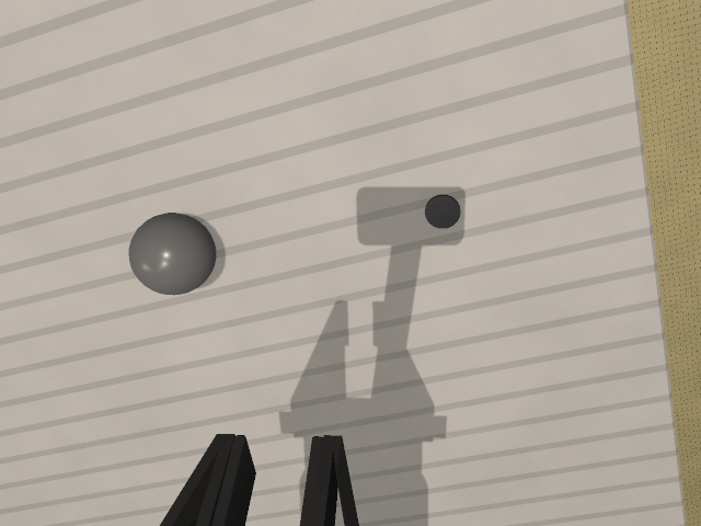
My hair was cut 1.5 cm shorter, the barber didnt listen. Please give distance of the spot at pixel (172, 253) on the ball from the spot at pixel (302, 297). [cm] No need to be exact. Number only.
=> 8
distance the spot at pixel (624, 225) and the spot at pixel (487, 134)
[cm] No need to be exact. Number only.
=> 9
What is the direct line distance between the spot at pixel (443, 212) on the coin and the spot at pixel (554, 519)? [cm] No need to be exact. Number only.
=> 24
